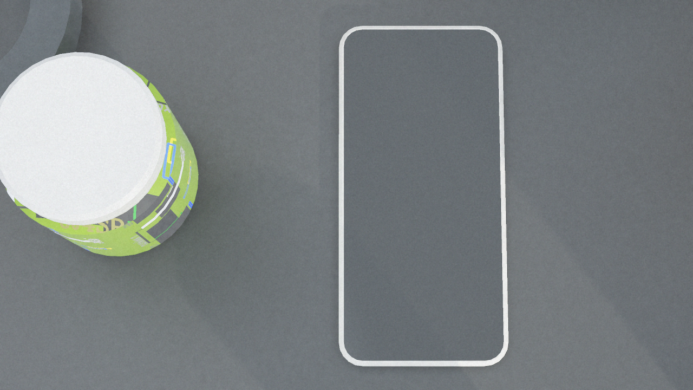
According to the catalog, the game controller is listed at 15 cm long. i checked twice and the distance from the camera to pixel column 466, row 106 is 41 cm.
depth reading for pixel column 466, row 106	41 cm
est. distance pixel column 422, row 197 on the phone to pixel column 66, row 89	12 cm
